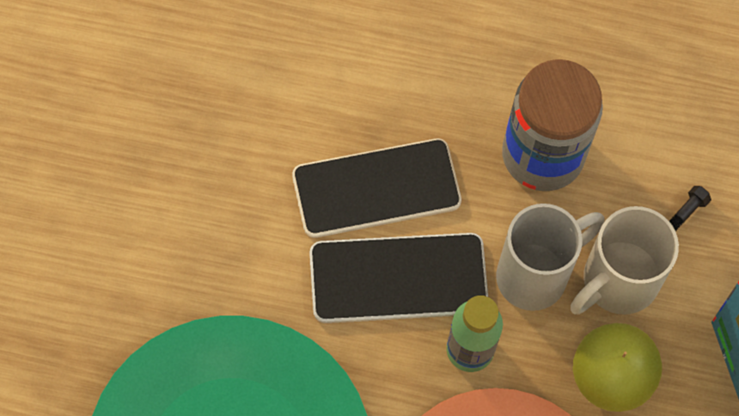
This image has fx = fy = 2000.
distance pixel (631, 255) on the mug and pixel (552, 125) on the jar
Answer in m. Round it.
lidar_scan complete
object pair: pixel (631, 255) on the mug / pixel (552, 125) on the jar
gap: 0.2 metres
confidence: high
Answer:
0.2 metres
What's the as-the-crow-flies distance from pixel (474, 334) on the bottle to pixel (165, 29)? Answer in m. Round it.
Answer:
0.5 metres
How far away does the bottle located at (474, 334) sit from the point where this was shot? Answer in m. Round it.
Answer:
2 metres
